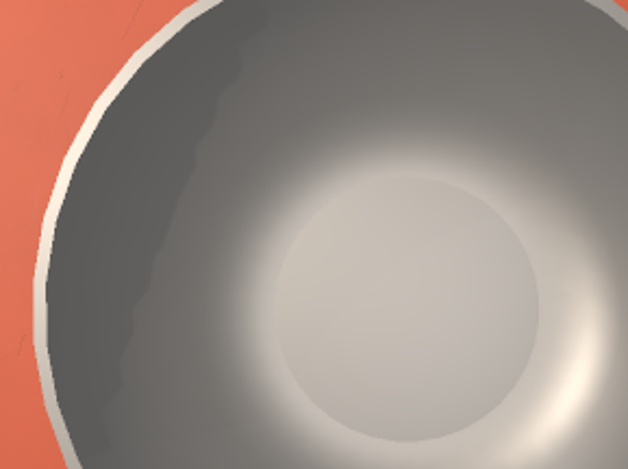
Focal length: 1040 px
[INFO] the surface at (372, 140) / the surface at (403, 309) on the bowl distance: 5 cm
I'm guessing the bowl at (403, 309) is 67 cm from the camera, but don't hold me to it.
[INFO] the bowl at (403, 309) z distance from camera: 27 cm
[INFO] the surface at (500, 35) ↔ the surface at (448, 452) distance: 11 cm
